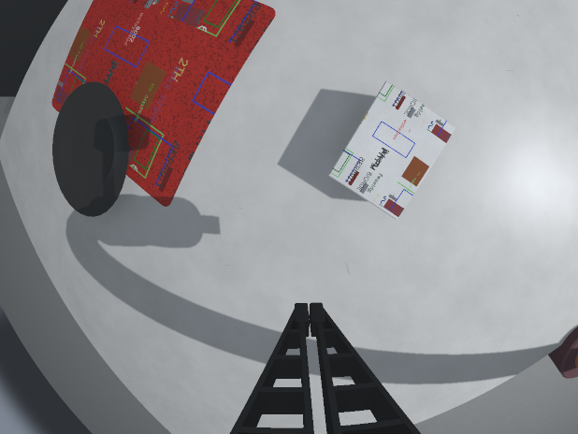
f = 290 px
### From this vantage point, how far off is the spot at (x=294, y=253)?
31.1 cm

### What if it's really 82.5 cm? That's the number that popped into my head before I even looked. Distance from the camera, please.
31.1 cm

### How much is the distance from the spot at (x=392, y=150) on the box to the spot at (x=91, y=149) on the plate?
39.2 cm

